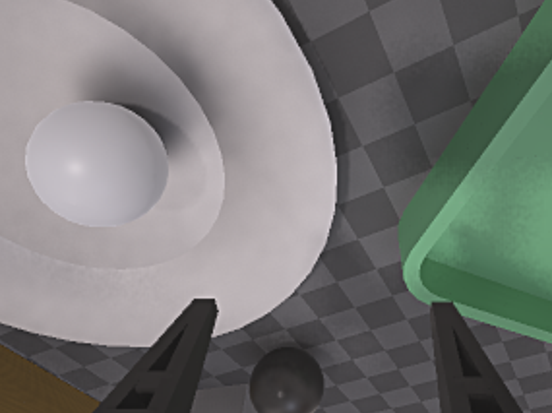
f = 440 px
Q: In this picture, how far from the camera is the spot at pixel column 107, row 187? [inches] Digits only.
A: 5.8
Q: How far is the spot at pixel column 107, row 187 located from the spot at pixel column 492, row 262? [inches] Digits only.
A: 6.6
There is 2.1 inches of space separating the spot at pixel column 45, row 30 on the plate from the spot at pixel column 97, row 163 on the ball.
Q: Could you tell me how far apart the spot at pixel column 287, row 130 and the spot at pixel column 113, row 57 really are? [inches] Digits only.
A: 2.5
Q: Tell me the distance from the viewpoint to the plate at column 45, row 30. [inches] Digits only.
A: 6.6
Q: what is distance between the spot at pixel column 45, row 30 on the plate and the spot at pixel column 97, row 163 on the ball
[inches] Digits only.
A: 2.1
